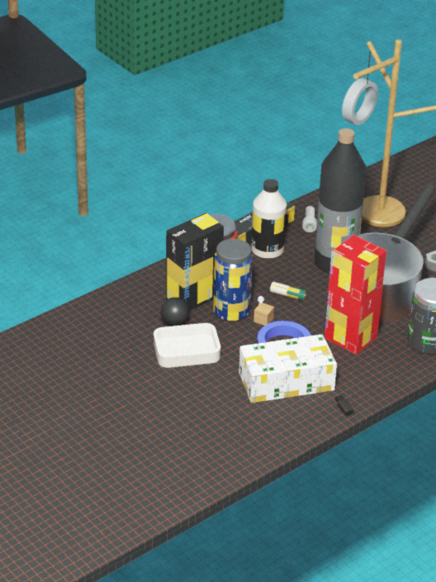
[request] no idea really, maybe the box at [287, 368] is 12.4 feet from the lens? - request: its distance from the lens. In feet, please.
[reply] Roughly 9.6 feet from the viewpoint.
